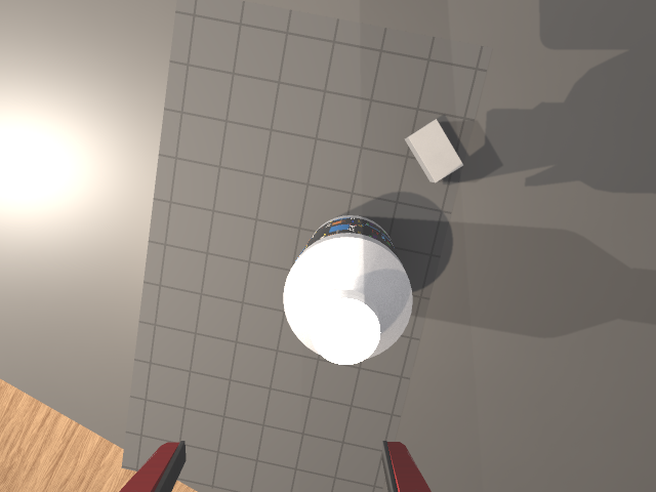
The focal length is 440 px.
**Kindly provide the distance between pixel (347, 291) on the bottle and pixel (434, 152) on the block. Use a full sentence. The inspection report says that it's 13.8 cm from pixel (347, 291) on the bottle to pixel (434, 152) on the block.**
The straight-line distance between pixel (347, 291) on the bottle and pixel (434, 152) on the block is 13.8 cm.

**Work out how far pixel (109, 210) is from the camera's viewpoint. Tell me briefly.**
The distance between the lens and pixel (109, 210) is 33.5 cm.

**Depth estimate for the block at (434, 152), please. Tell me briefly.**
The camera depth at the block at (434, 152) is 28.8 cm.

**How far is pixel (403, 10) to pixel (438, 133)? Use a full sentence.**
A string stretched from pixel (403, 10) to pixel (438, 133) would measure 8.8 cm.

